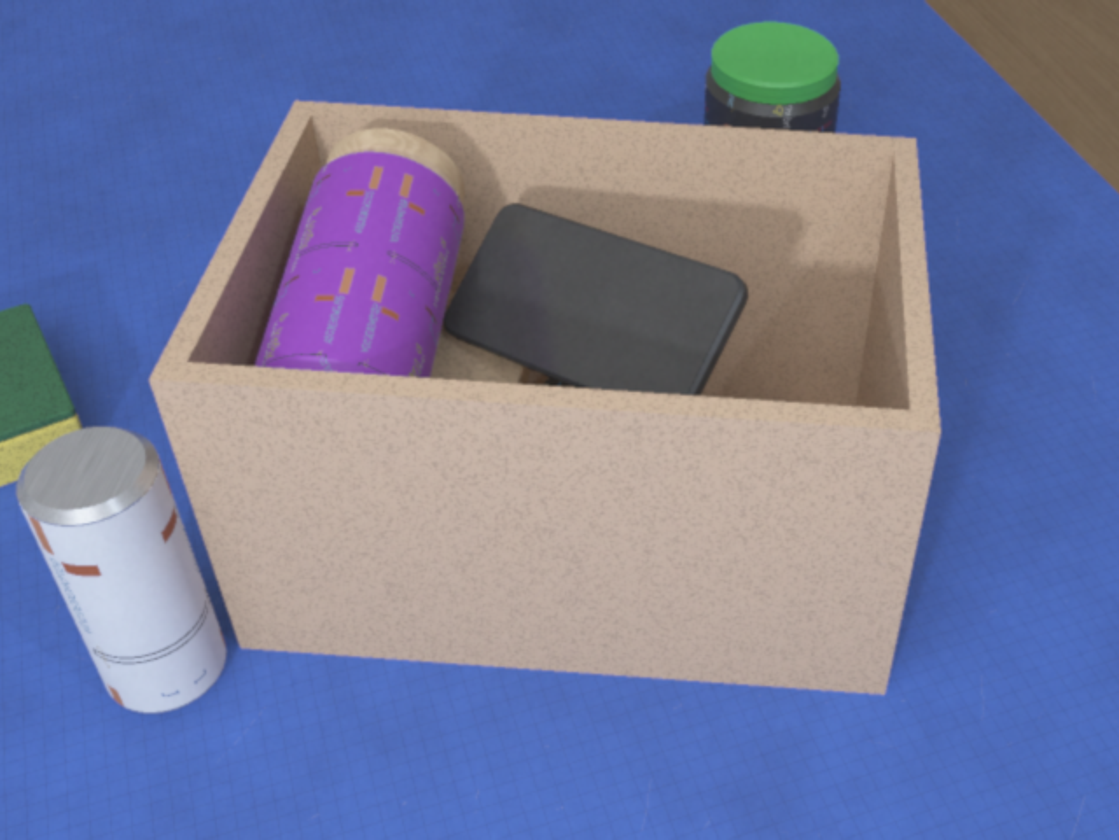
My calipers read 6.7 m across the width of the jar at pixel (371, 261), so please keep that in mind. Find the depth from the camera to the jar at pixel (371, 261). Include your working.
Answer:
6.7 m can't be right, so I'll go by the picture.
Physical span ≈ 6.7 cm
Opposite edges: (295, 241), (452, 276)
Span in pixels = √((452 − 295)² + (276 − 241)²) = 161 px
Focal length ≈ 1370 px
Depth = focal length × physical span ÷ span in pixels = 1370 × 6.7 ÷ 161 = 57.0 cm
